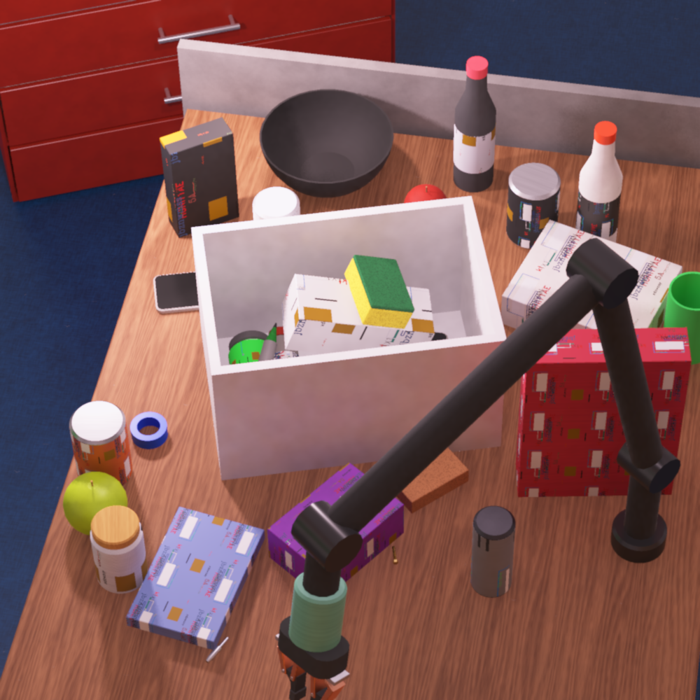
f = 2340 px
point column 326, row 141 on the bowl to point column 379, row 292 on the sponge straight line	1.7 feet
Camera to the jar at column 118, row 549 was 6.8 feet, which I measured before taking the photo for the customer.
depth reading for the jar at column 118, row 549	6.8 feet
